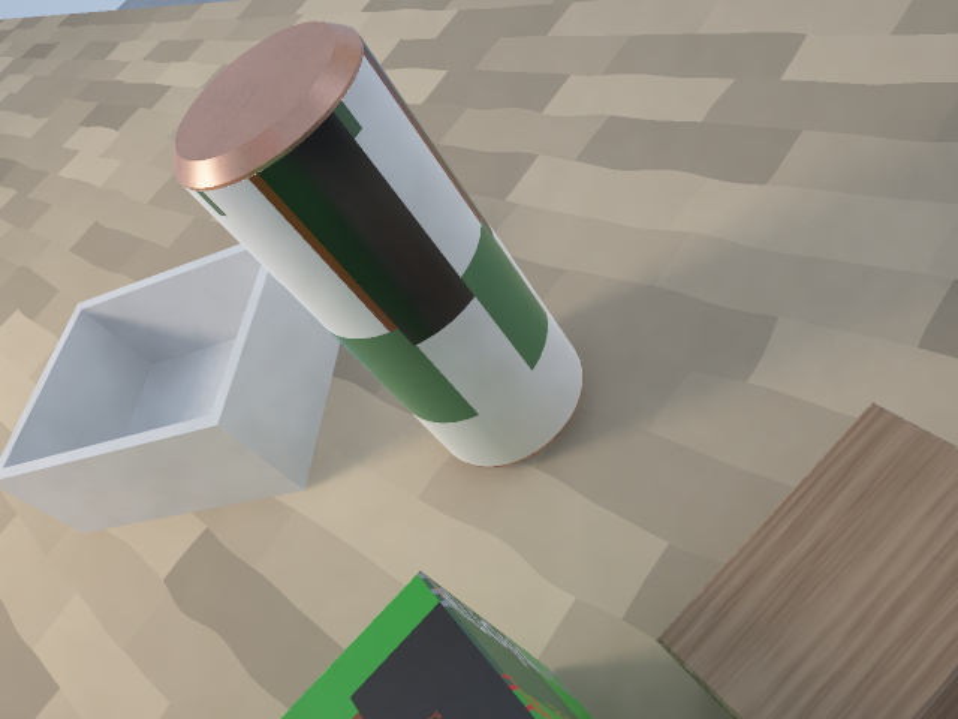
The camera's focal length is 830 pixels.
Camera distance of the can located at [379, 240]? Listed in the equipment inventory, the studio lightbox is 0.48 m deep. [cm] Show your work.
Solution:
Physical span ≈ 5.0 cm
Edges: (320, 322), (459, 183)
Apparent span = √((459 − 320)² + (322 − 183)²) = 197 px
Distance from the camera = focal length × physical span / apparent span = 830 × 5.0 / 197 = 21.1 cm
